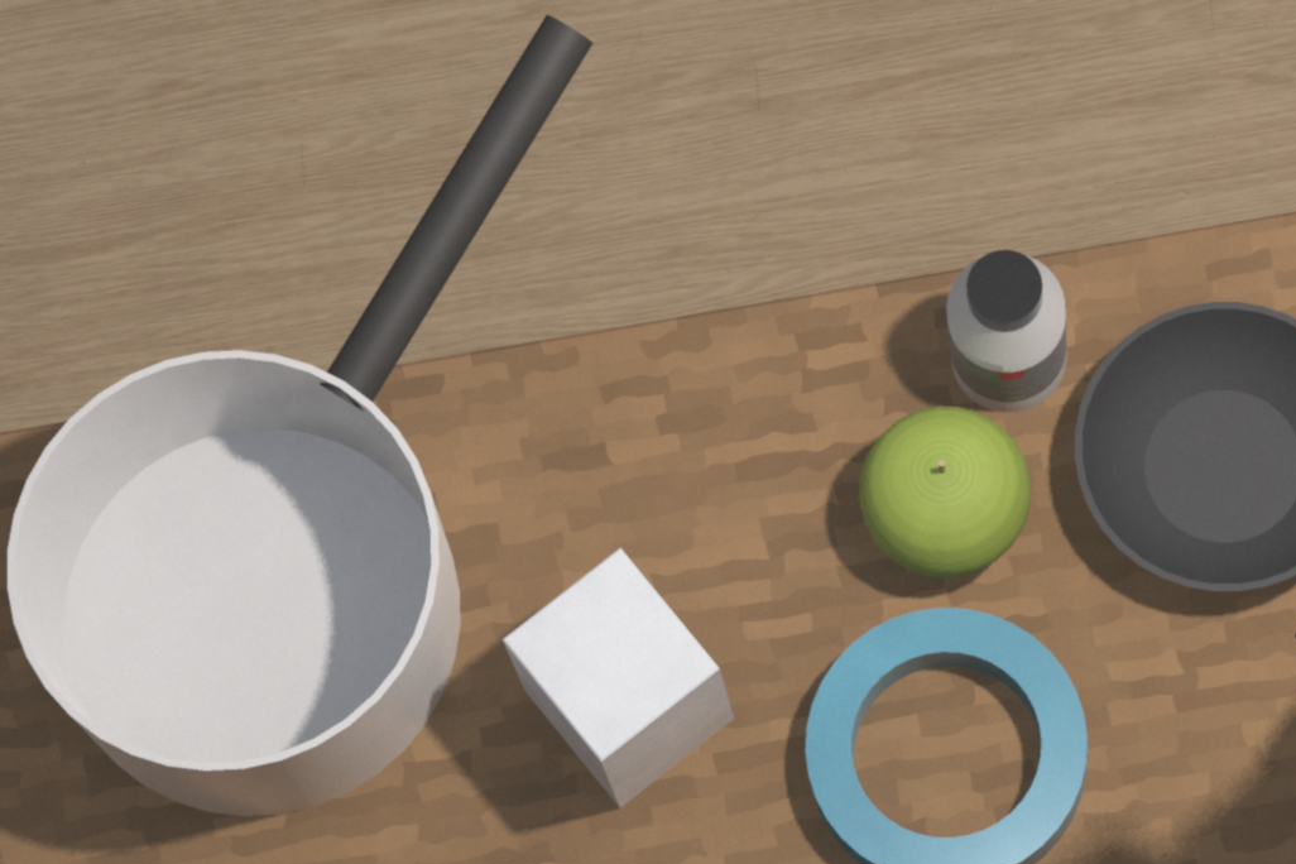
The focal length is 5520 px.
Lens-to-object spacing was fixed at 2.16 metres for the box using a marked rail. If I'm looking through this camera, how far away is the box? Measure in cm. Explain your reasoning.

Depth ≈ 216.0 cm (your figure)
So the depth is 216.0 cm.
